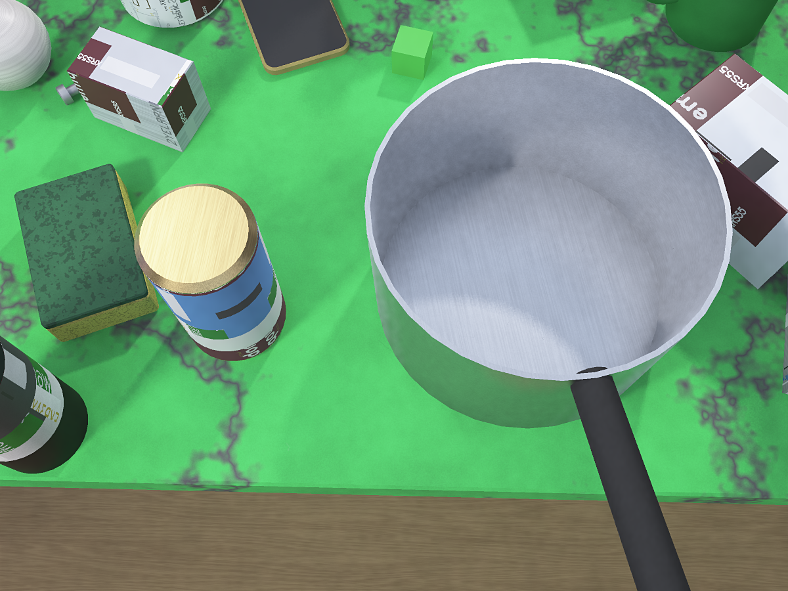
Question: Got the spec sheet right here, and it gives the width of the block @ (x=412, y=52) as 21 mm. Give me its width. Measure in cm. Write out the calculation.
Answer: Physical span = 2.1 cm, as given
Answer: 2.1 cm
